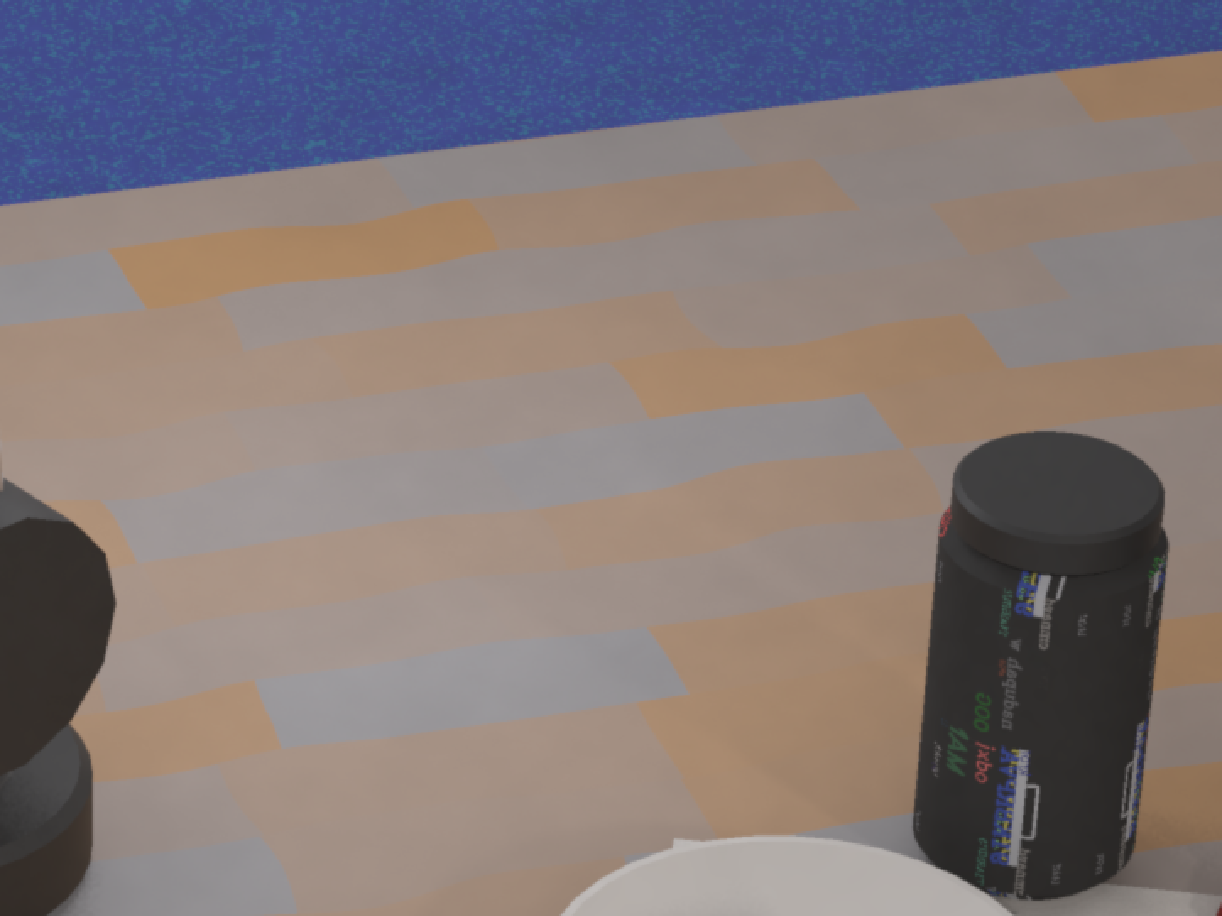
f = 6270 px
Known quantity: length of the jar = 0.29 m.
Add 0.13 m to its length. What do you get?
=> That comes to 0.42 m.
